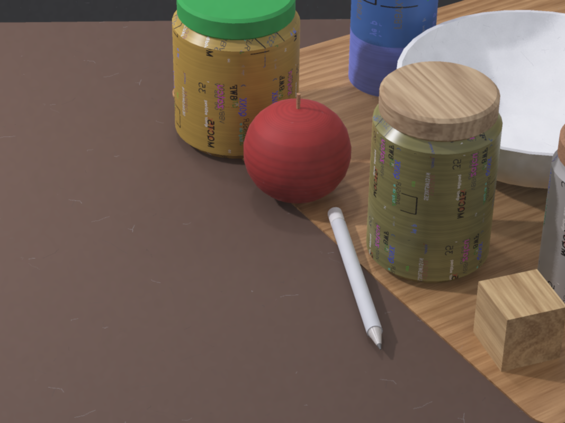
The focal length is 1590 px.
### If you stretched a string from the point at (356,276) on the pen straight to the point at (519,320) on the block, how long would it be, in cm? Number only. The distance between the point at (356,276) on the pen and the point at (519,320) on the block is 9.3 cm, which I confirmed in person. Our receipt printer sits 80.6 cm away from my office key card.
9.3

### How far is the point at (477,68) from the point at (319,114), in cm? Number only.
14.1

